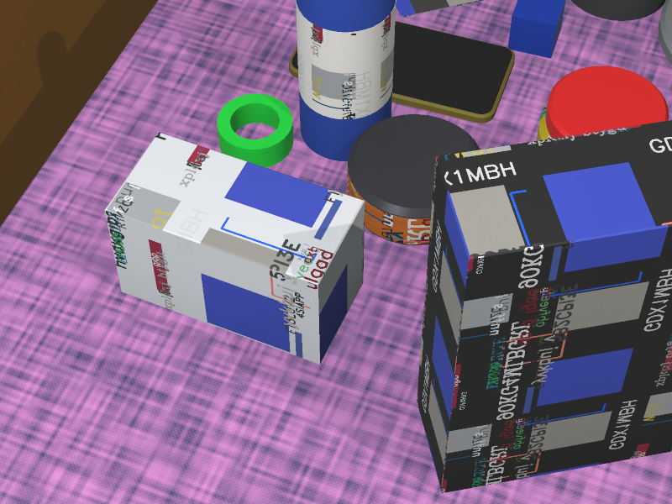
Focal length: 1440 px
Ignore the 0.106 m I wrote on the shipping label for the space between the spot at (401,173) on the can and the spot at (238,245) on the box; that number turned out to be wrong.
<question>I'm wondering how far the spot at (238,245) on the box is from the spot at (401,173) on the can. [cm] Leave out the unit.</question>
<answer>13.8</answer>
